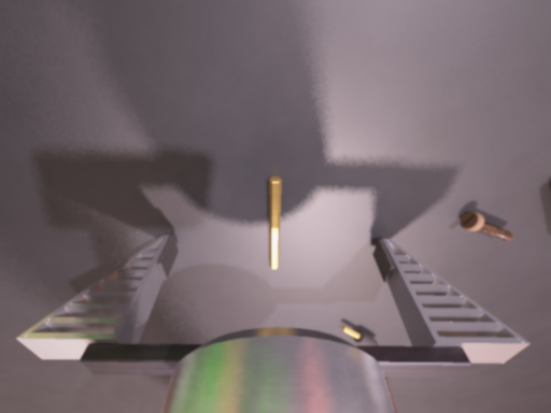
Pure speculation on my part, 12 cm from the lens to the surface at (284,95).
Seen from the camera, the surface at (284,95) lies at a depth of 9.3 cm.
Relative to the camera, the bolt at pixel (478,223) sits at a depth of 11.9 cm.
